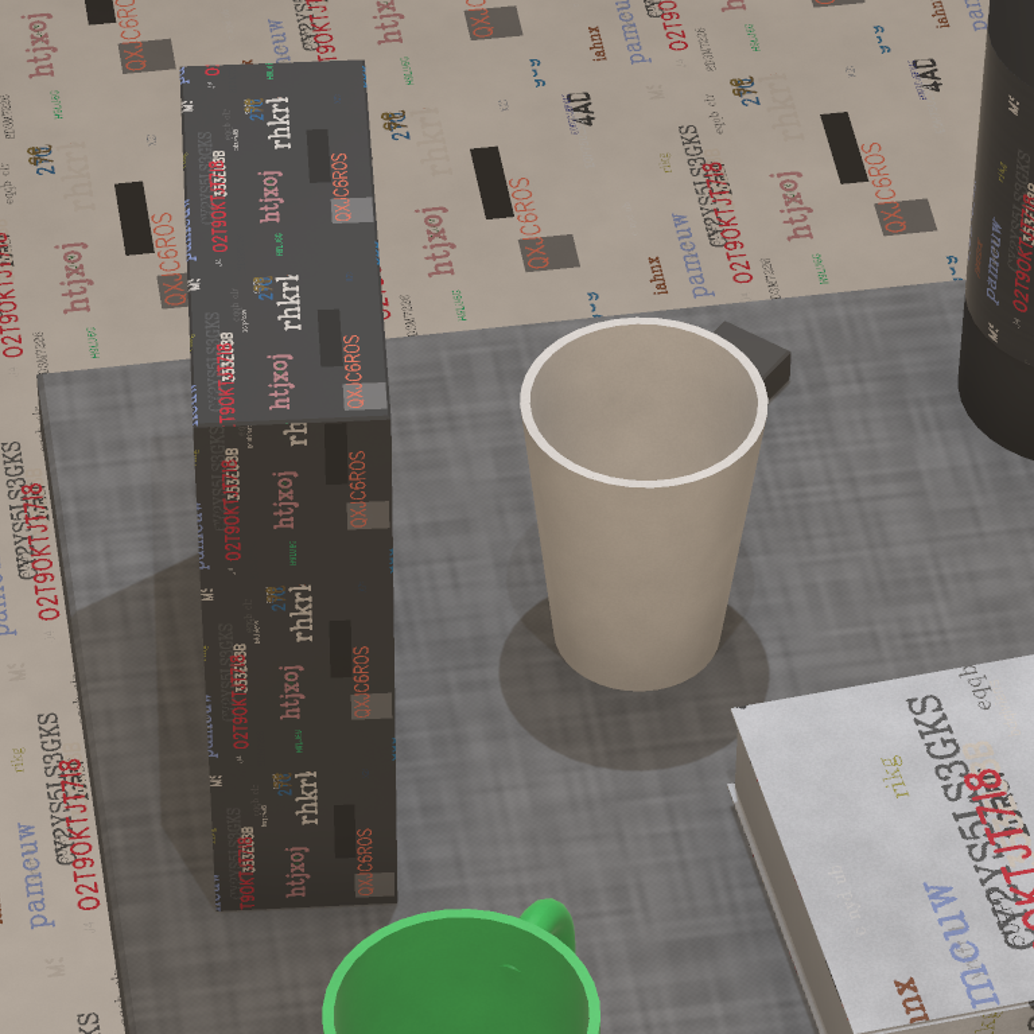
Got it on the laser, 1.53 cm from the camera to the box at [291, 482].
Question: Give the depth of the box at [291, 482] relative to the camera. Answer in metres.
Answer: It looks closer to 1.53 metres, so I'd double-check that 1.53 cm.

